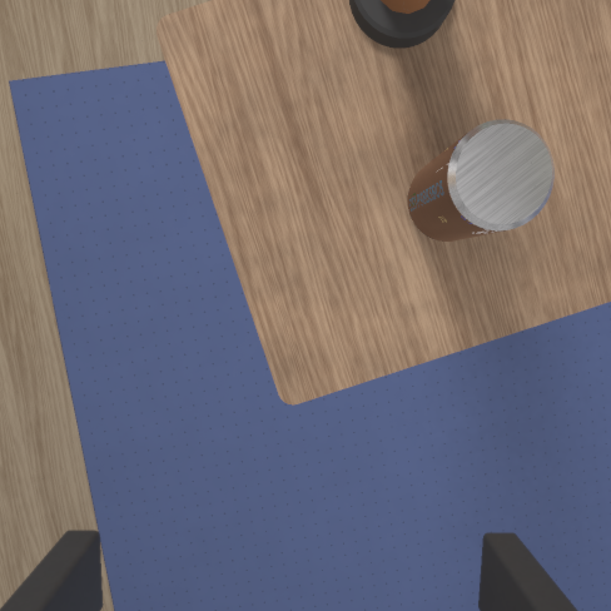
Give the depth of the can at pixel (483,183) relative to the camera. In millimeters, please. approximately 309mm
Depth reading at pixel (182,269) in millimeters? approximately 412mm
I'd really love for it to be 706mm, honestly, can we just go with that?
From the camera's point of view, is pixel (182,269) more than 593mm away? nope
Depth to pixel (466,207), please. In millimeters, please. approximately 309mm
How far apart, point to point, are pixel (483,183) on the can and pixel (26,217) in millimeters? approximately 1161mm
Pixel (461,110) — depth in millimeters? approximately 414mm
